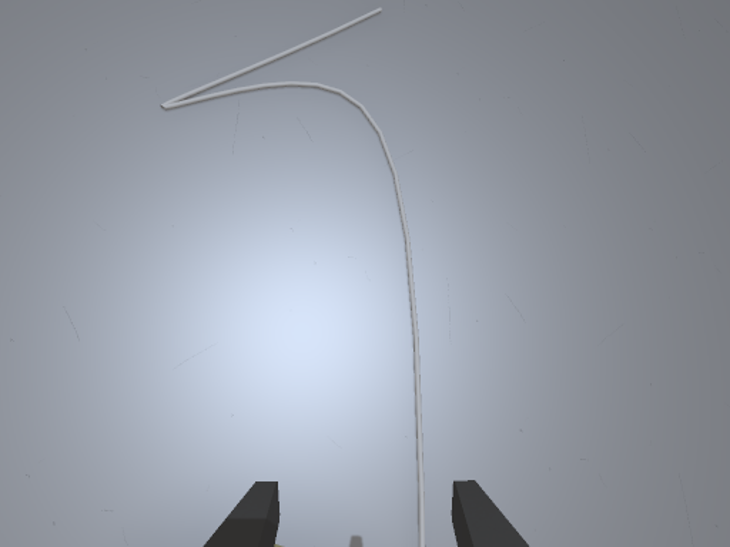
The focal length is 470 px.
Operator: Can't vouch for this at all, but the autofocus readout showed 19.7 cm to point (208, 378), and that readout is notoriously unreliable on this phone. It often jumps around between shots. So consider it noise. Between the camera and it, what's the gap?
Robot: ~24 cm
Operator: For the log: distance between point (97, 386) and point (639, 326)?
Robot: ~31.1 cm
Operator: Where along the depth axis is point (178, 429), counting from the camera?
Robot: ~23 cm
